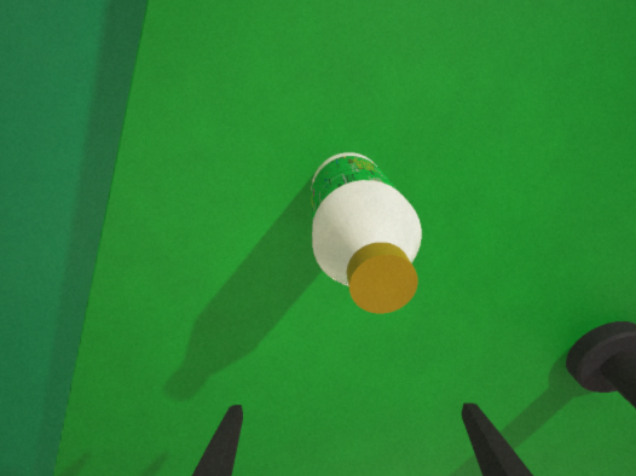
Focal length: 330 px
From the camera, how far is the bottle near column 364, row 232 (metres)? 0.158 m
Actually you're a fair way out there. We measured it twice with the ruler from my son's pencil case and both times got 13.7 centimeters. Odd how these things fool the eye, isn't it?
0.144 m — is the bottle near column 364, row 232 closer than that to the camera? yep
